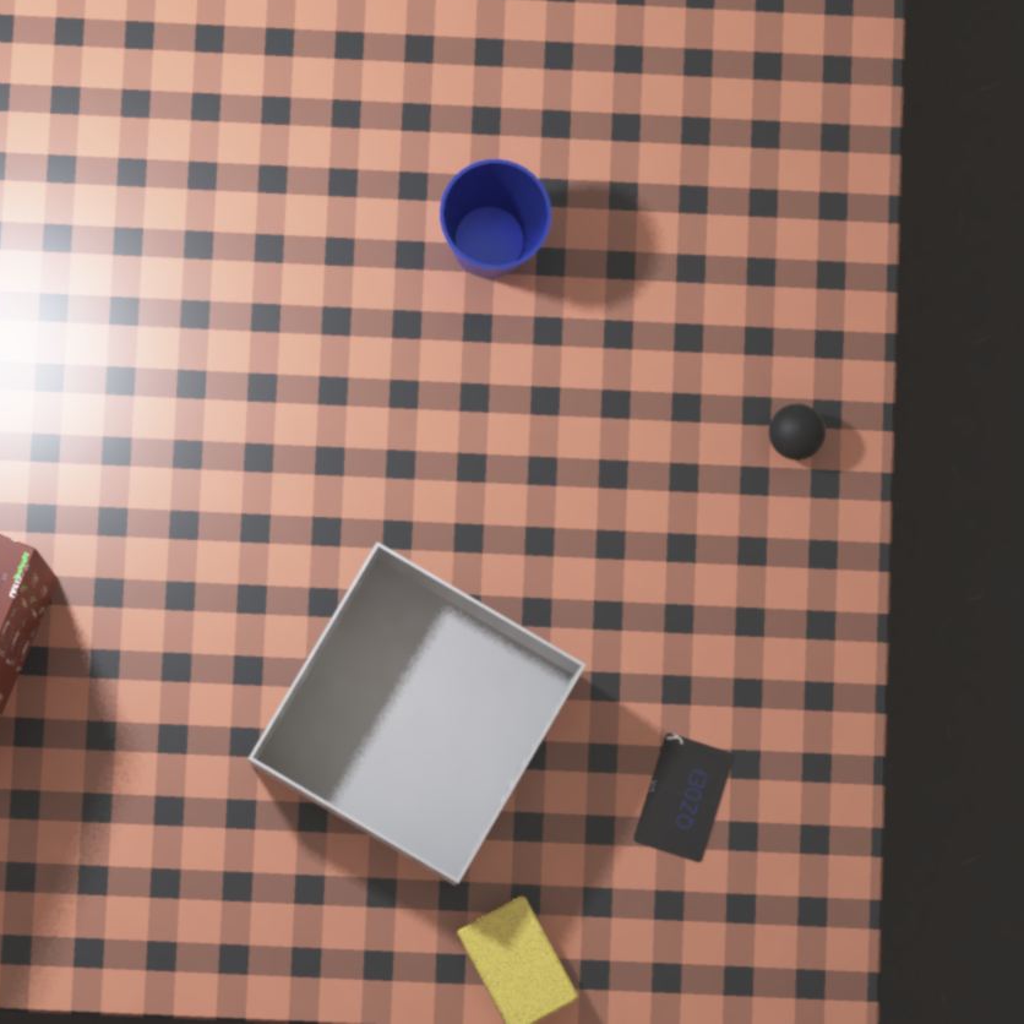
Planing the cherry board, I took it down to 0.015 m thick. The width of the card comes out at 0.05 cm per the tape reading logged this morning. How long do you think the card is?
approx. 0.09 m

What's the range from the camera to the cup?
approx. 2.74 m

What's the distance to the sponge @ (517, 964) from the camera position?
approx. 2.64 m

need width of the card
Roughly 0.05 m. The 0.05 cm figure must have the wrong number or unit.

